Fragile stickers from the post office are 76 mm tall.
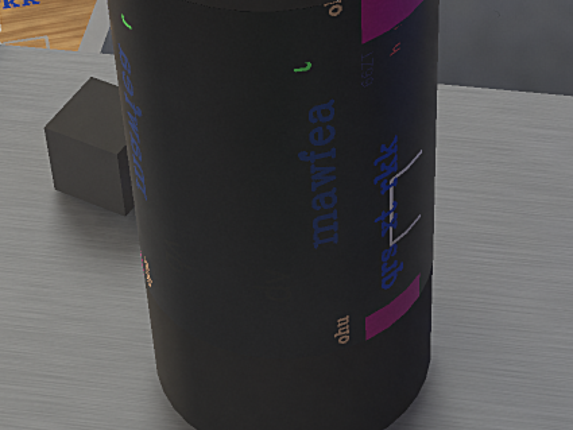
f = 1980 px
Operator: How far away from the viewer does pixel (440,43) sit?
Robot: 778 mm
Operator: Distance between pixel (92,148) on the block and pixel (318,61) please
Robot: 160 mm
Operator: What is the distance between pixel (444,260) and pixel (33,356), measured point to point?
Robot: 120 mm
